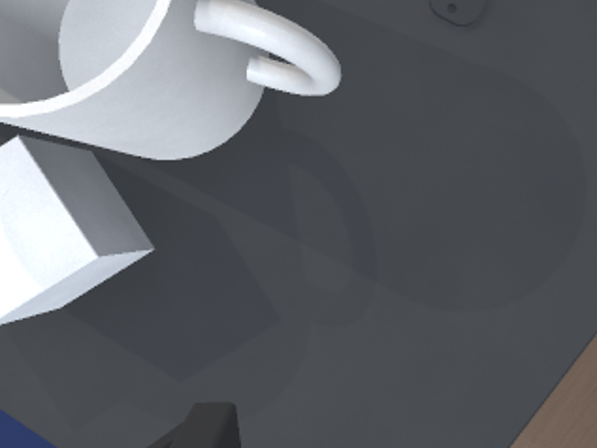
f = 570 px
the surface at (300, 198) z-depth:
24.5 cm
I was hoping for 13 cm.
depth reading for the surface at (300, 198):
24.5 cm
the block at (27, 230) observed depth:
21.1 cm
